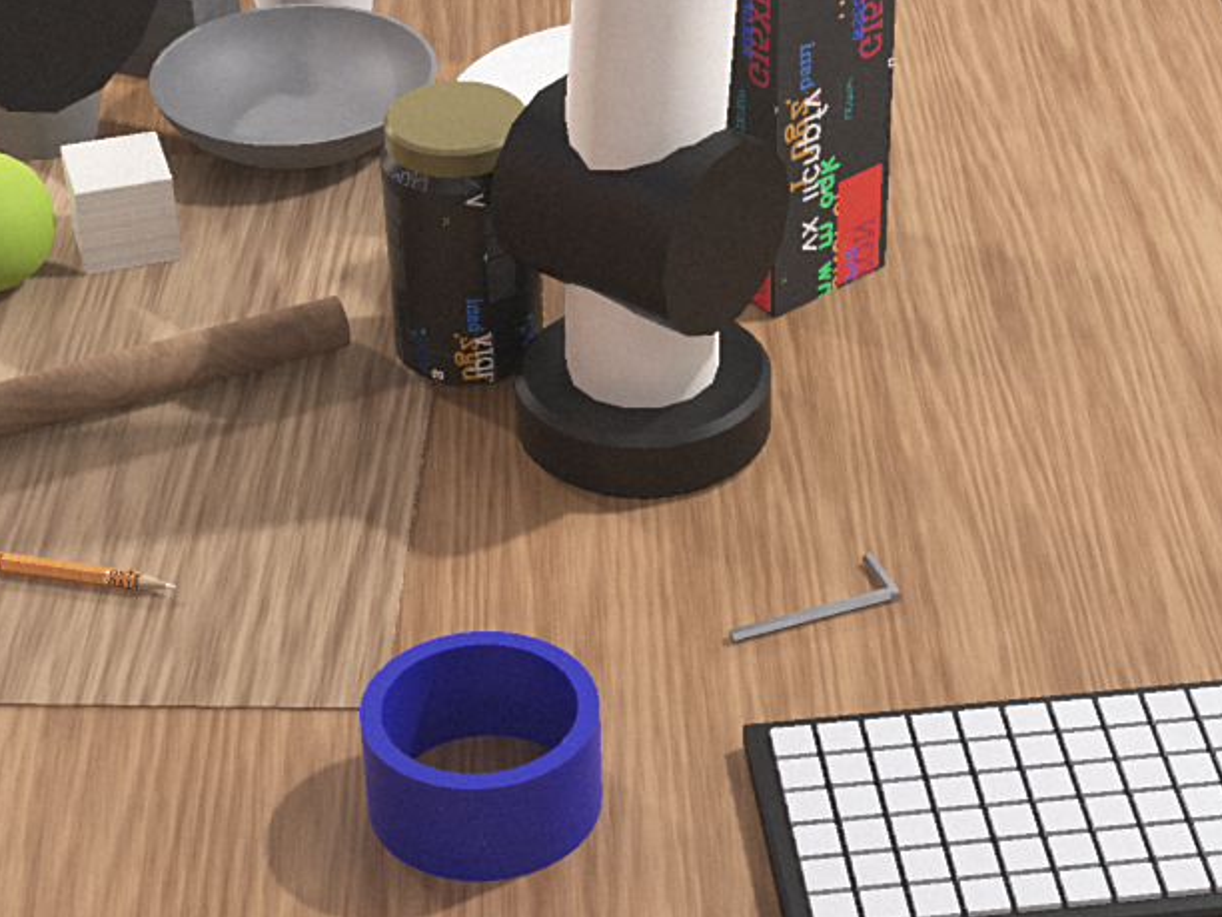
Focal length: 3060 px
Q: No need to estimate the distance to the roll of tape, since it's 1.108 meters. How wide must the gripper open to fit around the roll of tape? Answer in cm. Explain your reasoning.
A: Distance from the camera ≈ 110.8 cm (your figure)
Endpoints: (363, 759), (600, 752)
Size in pixels = √((600 - 363)² + (759 - 752)²) = 237 px
Real size = distance from the camera × size in pixels / focal length = 110.8 × 237 / 3060 = 8.6 cm
